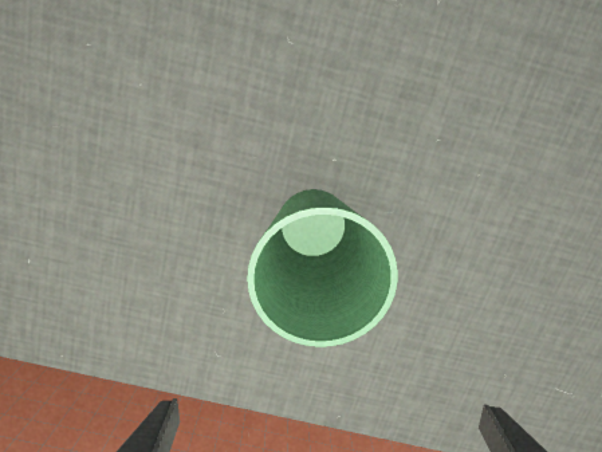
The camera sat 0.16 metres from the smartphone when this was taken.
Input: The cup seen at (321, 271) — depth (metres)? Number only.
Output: 0.276
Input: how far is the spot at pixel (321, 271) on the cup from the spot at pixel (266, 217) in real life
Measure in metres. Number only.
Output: 0.054
